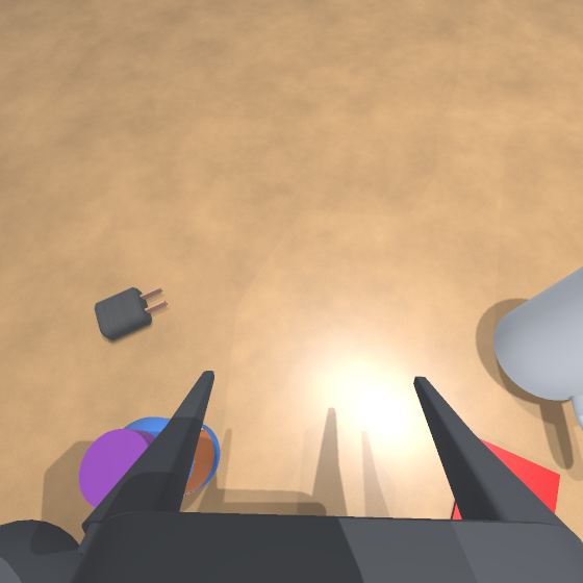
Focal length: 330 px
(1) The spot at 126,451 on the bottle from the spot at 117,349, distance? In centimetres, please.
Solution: The Euclidean distance from the spot at 126,451 on the bottle to the spot at 117,349 measures 13 centimetres.
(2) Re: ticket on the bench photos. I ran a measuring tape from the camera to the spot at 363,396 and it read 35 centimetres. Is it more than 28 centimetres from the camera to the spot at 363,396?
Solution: Yes
